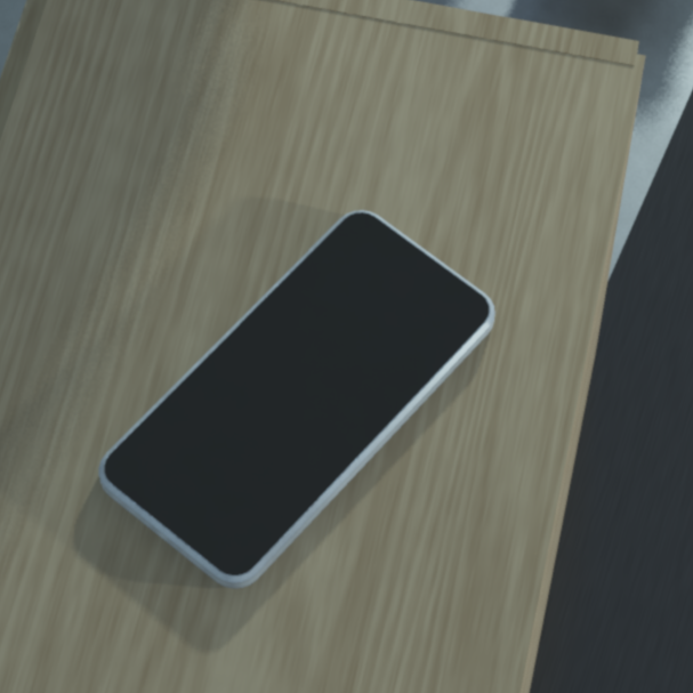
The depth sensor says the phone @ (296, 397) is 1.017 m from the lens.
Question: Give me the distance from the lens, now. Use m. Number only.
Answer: 1.017

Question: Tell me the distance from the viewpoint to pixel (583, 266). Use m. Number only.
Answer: 1.054

